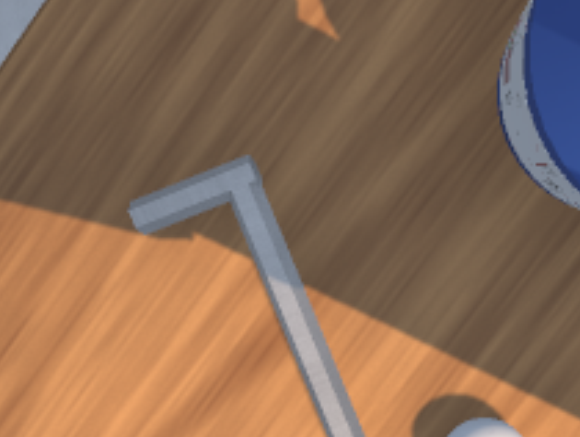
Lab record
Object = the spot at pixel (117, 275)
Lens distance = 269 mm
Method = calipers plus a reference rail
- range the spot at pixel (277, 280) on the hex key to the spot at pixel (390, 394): 44 mm
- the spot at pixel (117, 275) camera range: 269 mm
